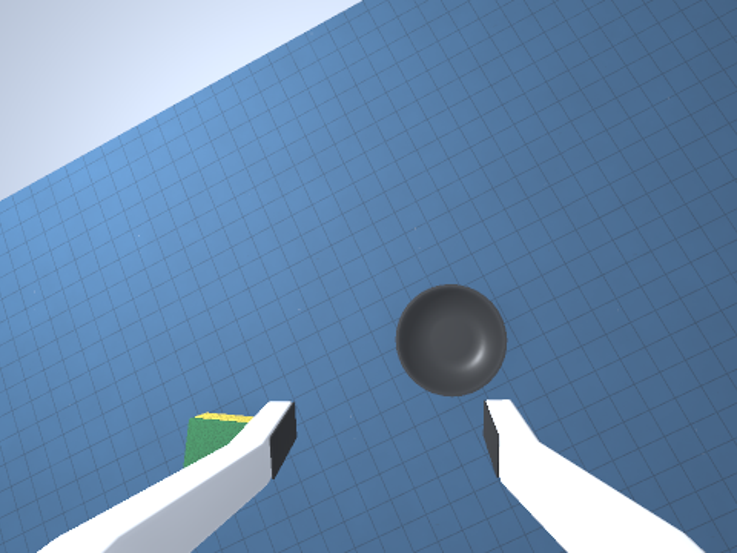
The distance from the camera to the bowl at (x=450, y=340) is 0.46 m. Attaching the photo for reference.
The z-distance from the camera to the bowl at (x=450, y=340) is 0.46 m.
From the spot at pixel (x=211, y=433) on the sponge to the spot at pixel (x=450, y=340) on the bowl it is 0.307 m.
